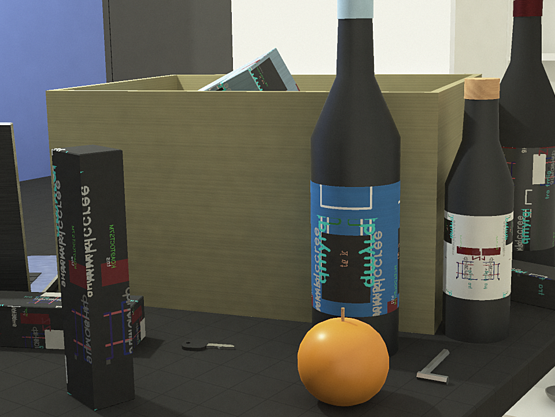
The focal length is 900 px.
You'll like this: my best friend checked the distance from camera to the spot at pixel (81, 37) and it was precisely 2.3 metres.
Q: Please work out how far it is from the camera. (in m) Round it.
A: 2.3 metres.
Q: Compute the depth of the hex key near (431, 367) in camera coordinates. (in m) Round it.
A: 0.93 metres.
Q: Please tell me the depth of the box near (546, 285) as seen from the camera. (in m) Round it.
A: 1.14 metres.
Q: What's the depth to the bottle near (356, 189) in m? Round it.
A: 0.93 metres.
